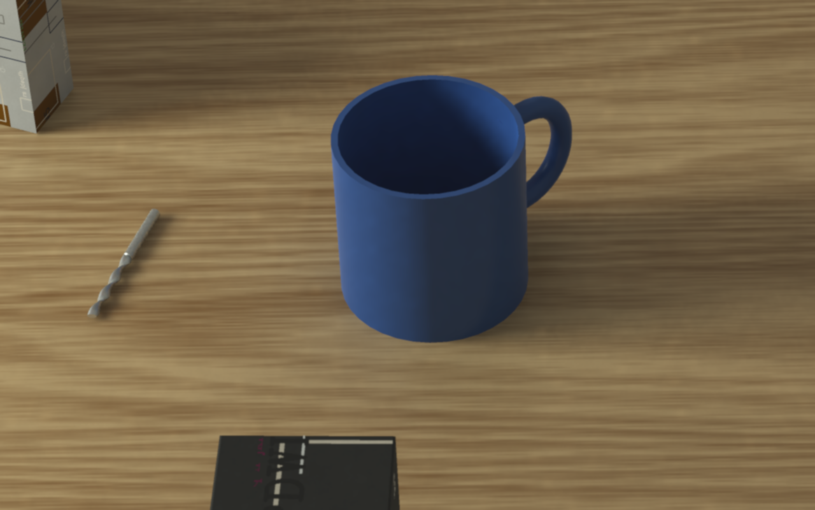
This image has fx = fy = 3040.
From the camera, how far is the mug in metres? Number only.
1.3
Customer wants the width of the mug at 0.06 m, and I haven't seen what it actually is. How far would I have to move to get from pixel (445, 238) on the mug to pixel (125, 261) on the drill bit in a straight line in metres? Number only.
0.17
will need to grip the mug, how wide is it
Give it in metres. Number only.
0.09
